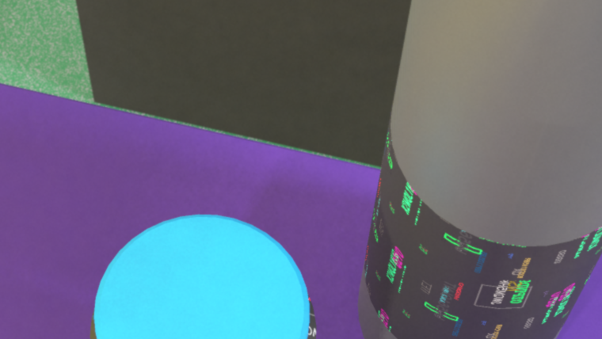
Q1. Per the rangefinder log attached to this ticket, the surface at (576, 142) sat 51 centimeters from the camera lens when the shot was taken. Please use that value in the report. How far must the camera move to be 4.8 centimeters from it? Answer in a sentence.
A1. Going by the figure you gave, it's 46.2 centimeters.

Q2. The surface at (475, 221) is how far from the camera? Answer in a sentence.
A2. The depth is 57.8 centimeters.

